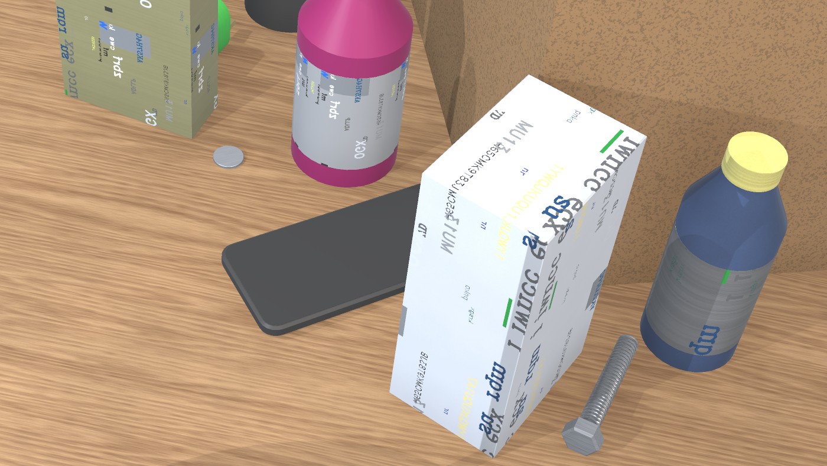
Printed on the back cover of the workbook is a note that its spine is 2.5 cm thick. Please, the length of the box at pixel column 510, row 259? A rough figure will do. 19 cm
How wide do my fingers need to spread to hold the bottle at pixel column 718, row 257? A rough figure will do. 5 cm
